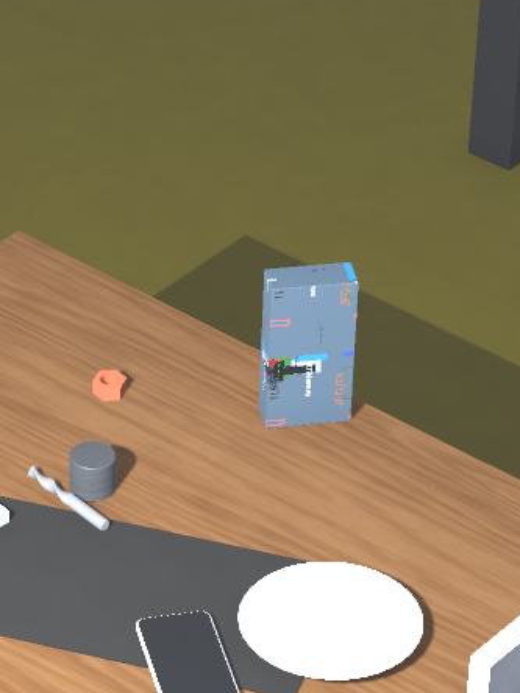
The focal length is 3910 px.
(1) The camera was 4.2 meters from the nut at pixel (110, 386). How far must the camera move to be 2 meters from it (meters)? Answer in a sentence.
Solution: That would be 2.2 meters.
